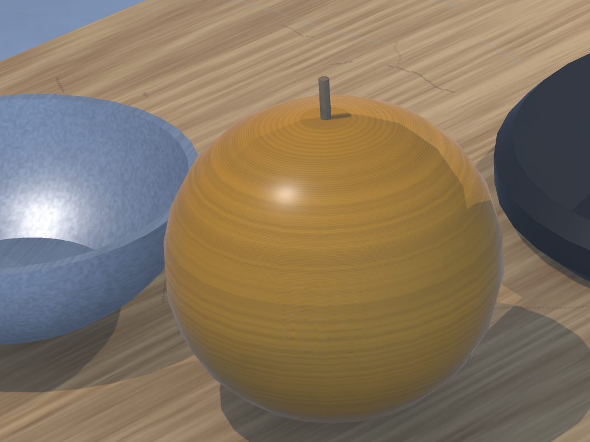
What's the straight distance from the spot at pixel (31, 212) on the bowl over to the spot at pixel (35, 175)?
Going straight from the spot at pixel (31, 212) on the bowl to the spot at pixel (35, 175) covers 0.4in.
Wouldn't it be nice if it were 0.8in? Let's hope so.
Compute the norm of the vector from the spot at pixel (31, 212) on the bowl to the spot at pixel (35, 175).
Measured in 3D, the distance from the spot at pixel (31, 212) on the bowl to the spot at pixel (35, 175) is 0.4in.
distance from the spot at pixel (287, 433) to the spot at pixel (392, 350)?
In the real scene, the spot at pixel (287, 433) and the spot at pixel (392, 350) are separated by 1.8in, point to point.
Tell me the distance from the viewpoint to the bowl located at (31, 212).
The distance from the camera to the bowl located at (31, 212) is 33.9in.
